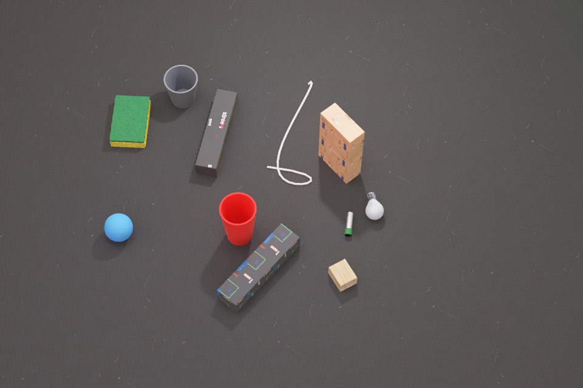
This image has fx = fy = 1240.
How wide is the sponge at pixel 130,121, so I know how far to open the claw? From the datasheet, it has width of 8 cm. 8 cm
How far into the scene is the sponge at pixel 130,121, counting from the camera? It's 275 cm away.
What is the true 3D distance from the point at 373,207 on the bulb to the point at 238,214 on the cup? 29 cm
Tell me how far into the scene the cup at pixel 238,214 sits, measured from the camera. It's 263 cm away.
